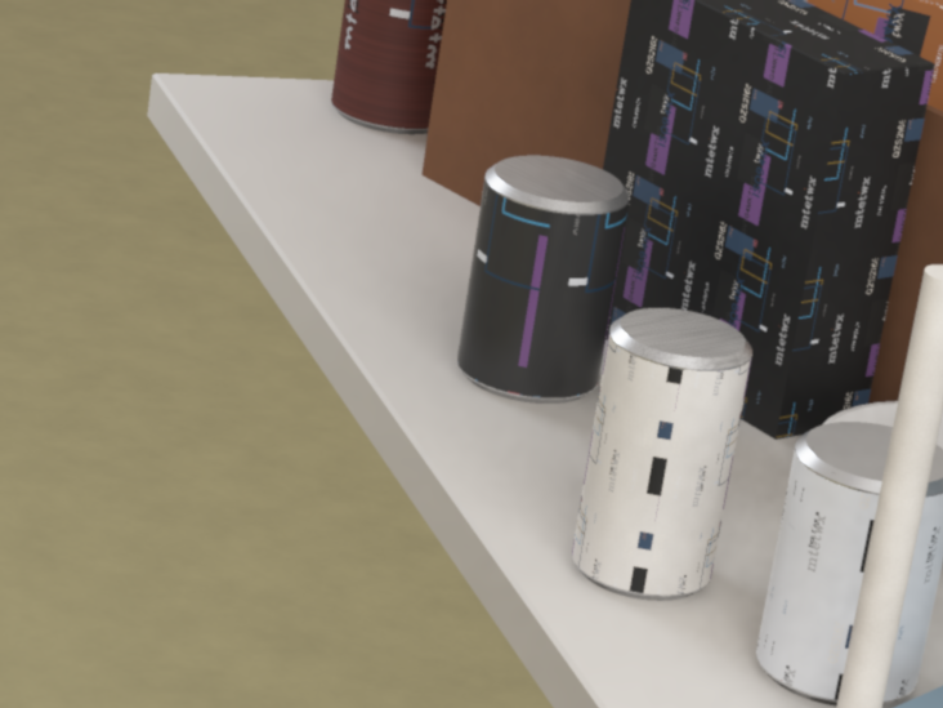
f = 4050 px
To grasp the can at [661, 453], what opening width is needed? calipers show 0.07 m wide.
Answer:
0.07 m
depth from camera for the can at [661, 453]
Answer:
1.96 m
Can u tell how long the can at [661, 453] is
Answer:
0.14 m
